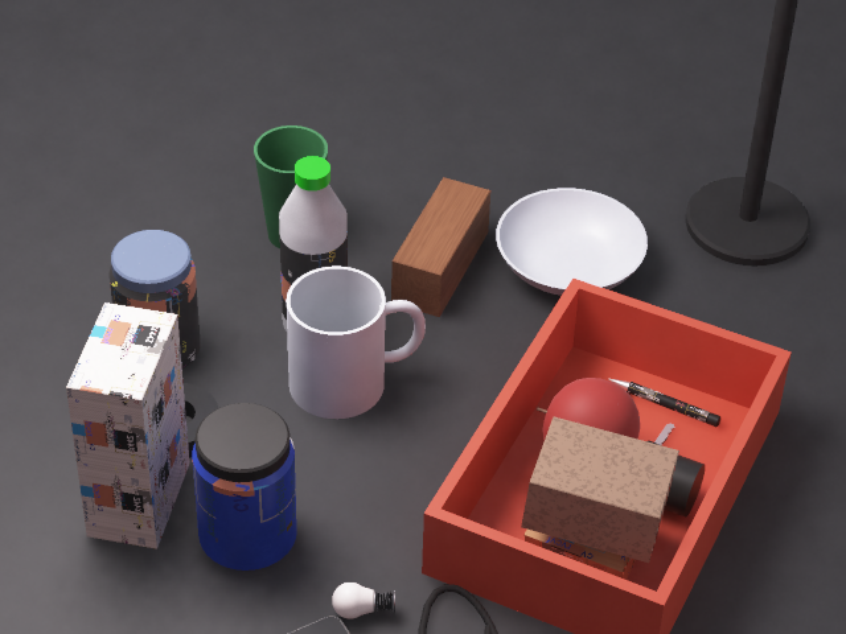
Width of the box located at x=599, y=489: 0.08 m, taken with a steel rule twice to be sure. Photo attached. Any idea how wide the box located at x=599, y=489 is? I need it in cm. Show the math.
Actual size ≈ 8.0 cm, as given
There's nothing to calculate: the width is 8.0 cm.
